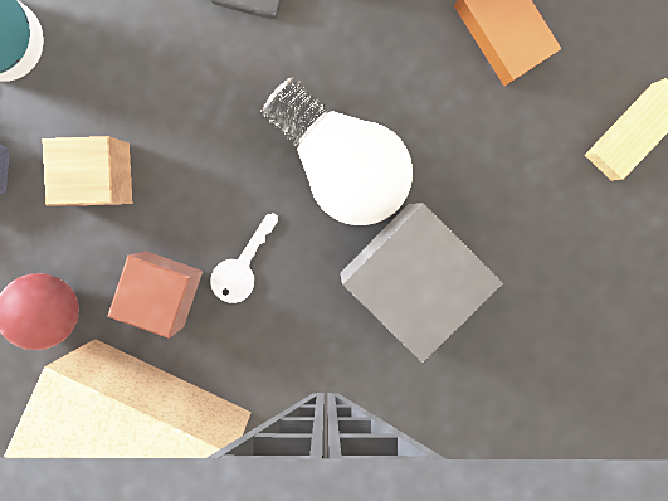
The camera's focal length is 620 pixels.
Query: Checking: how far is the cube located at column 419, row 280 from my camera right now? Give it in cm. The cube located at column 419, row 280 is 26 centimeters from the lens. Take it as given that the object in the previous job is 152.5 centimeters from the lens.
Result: 26 centimeters.
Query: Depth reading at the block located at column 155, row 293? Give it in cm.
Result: 27.8 centimeters.
